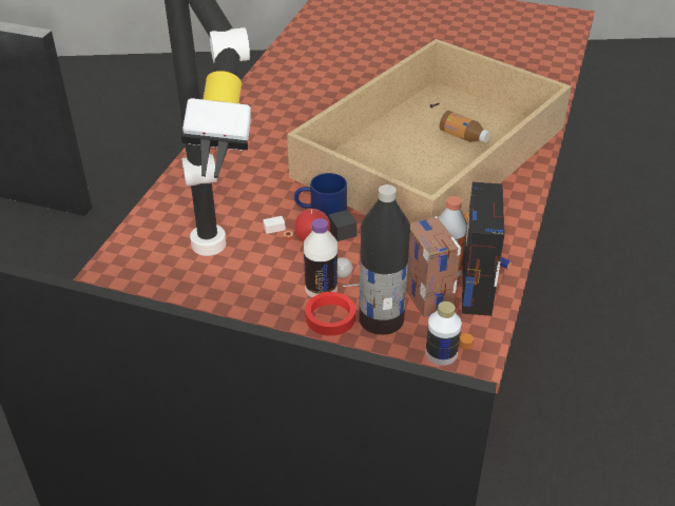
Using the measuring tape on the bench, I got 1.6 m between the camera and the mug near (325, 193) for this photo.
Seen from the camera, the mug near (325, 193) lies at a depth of 1.6 m.
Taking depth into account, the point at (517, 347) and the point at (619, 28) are 1.78 m apart.
